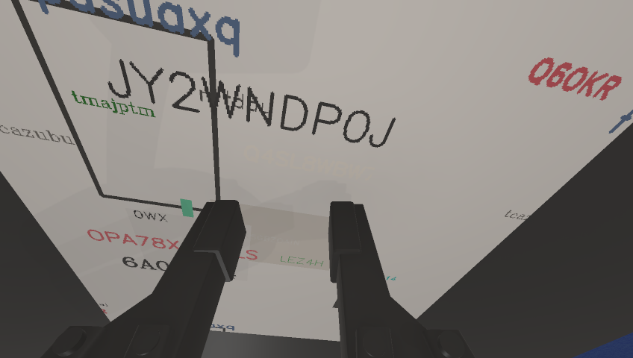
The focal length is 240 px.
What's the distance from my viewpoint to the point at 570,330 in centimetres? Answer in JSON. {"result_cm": 18.2}
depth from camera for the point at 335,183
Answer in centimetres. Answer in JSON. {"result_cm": 9.4}
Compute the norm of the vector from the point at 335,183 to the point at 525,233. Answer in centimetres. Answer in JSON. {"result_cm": 9.4}
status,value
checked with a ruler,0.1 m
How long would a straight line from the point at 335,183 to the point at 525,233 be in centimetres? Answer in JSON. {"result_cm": 10}
